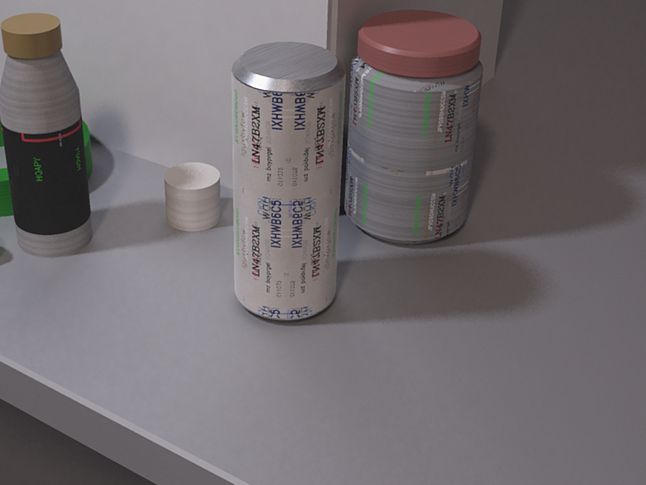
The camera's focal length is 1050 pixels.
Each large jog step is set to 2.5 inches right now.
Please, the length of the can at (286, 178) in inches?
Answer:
5.5
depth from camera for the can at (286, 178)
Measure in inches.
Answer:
19.2
